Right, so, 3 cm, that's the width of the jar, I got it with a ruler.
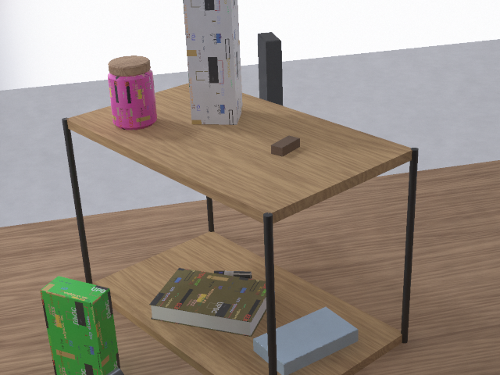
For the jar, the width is 3 cm.
